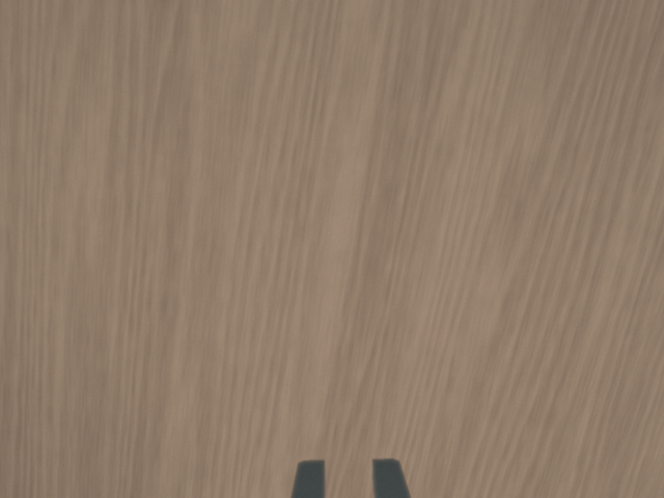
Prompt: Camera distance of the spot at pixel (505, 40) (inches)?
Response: 8.6 in.

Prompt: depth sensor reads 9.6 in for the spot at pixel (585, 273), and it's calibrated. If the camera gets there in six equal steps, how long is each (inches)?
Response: 1.6 in.

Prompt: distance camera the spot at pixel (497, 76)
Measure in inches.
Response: 8.7 in.

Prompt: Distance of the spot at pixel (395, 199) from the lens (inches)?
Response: 9.2 in.

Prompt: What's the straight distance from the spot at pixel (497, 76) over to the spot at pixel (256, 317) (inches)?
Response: 4.4 in.

